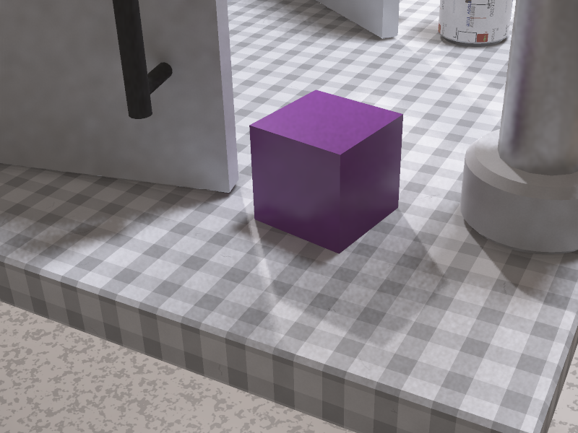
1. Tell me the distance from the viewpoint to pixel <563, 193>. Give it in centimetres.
34 cm.
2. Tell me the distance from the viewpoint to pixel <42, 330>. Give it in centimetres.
132 cm.
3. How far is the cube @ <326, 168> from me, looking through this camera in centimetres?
35 cm.
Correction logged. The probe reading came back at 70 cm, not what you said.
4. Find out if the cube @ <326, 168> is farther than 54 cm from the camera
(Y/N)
Y.
